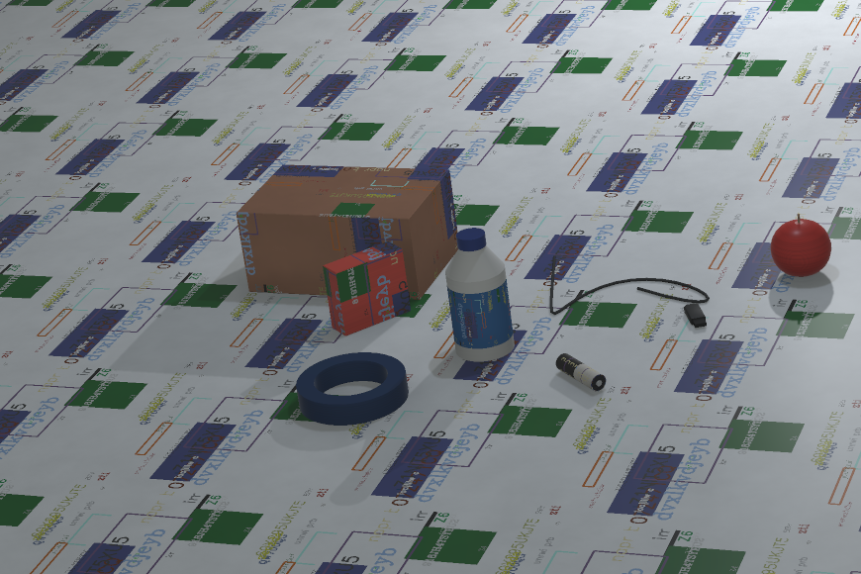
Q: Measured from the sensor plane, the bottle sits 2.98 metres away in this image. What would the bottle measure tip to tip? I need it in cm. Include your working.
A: Distance from the camera = 298.0 cm, as given
Edge pixels: (469, 228), (486, 360)
Apparent span = sqrt((486 - 469)**2 + (360 - 228)**2) = 133 px
Focal length ~ 2670 px
True span = distance from the camera * apparent span / focal length = 298.0 * 133 / 2670 = 14.8 cm
